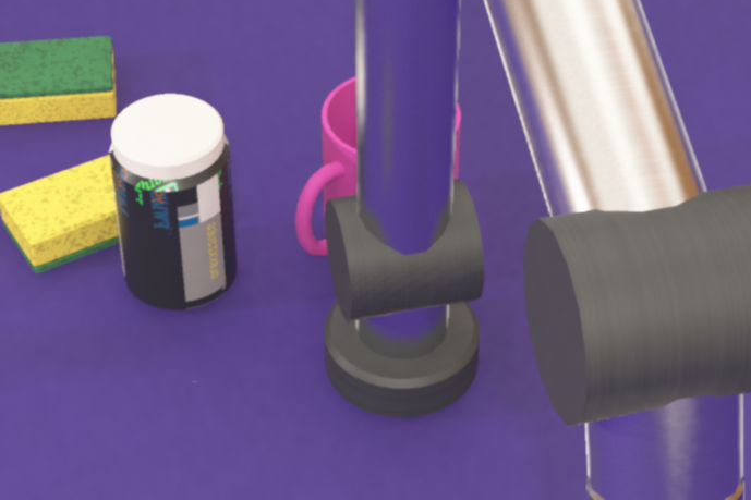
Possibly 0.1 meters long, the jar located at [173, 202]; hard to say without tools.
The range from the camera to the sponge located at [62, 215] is 1.275 meters.
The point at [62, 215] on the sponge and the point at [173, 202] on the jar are 0.127 meters apart.
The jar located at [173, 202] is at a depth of 1.183 meters.
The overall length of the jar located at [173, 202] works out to 0.141 meters.
